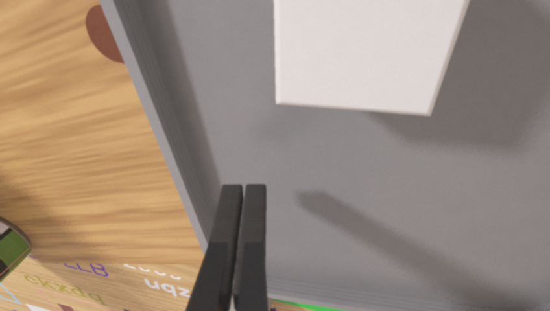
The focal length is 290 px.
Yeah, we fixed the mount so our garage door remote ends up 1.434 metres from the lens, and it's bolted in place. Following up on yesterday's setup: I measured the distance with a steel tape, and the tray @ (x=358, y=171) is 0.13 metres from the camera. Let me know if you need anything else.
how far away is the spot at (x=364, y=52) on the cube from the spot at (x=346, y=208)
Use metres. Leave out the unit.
0.097

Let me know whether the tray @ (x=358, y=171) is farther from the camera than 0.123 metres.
yes

